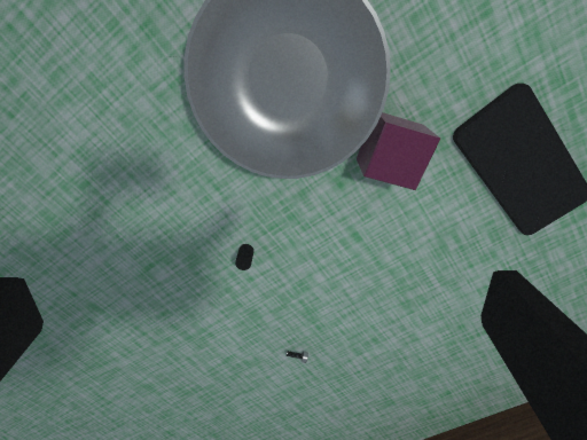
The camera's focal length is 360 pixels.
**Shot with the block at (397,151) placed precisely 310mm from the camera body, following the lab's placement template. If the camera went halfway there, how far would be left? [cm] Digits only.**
15.5

